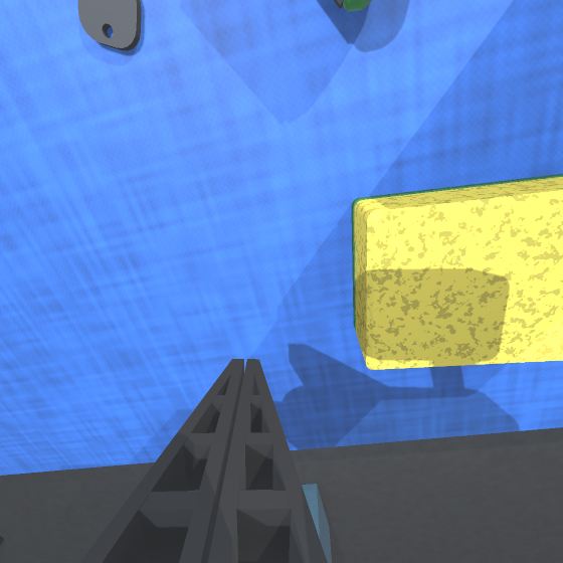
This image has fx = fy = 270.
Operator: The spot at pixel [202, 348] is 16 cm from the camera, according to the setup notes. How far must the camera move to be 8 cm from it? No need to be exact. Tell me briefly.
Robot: Going by the figure you gave, it's 8 cm.
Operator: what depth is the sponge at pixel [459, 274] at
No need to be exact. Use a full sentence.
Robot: In camera coordinates, the sponge at pixel [459, 274] has a depth of 10 cm.
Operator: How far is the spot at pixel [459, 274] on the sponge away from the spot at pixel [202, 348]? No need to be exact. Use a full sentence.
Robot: Going straight from the spot at pixel [459, 274] on the sponge to the spot at pixel [202, 348] covers 13 cm.
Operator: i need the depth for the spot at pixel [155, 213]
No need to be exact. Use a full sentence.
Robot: The z-distance from the camera to the spot at pixel [155, 213] is 13 cm.
